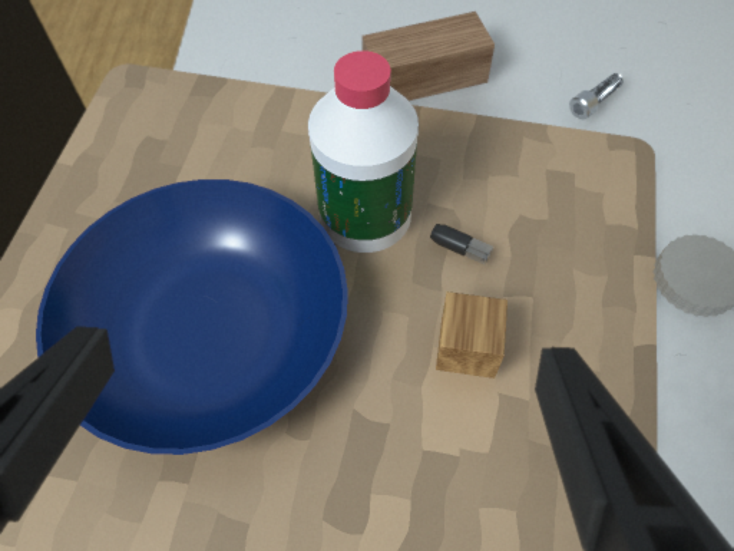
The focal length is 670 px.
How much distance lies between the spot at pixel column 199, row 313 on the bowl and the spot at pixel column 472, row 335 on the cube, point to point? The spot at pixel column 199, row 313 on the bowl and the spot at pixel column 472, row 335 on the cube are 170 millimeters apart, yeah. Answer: It comes to 170 millimeters.
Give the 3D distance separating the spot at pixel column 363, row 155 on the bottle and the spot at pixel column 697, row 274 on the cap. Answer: 226 millimeters
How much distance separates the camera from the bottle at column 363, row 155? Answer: The camera is 366 millimeters from the bottle at column 363, row 155.
